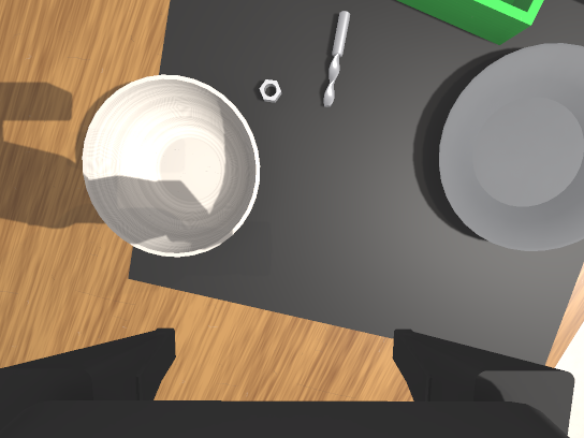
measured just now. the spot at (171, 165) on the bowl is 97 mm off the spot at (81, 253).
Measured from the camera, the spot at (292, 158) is 205 mm away.
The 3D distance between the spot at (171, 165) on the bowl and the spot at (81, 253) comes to 97 mm.
